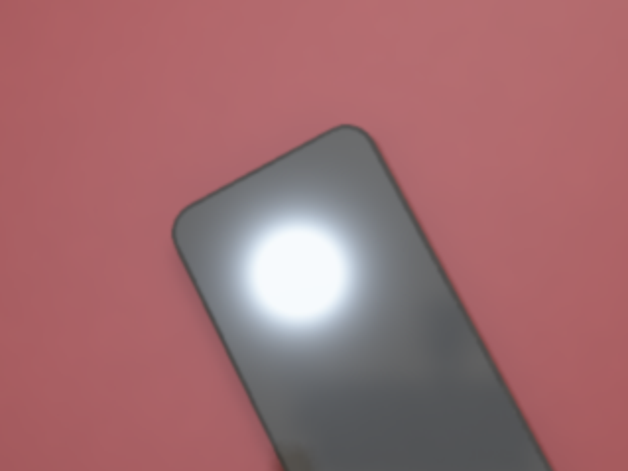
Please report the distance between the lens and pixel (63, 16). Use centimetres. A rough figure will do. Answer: 33
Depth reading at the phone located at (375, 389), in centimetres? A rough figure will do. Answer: 30
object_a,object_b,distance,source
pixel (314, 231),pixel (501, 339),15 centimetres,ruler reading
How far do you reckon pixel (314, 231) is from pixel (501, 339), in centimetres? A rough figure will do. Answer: 15
